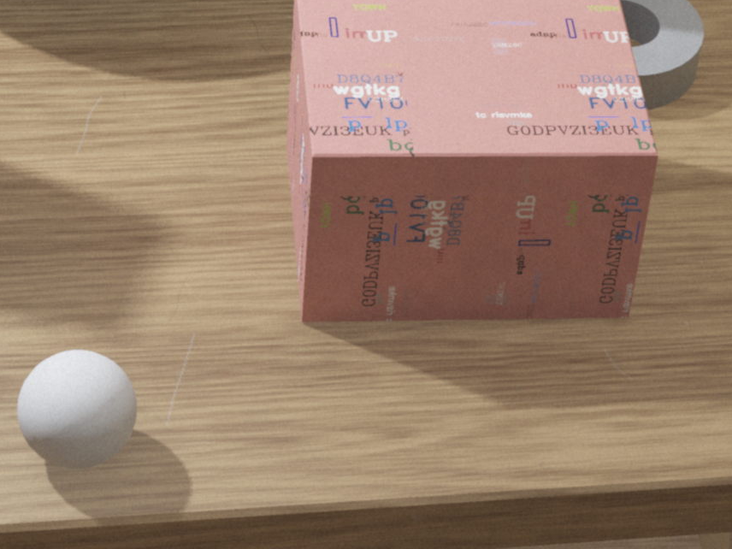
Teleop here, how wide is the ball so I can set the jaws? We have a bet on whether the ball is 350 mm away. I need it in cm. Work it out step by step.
Depth ~ 84.7 cm
Edges: (17, 409), (136, 409)
Span in the image = 136 - 17 = 119 px
Focal length ~ 2540 px
Physical span = depth * span in the image / focal length = 84.7 * 119 / 2540 = 4.0 cm
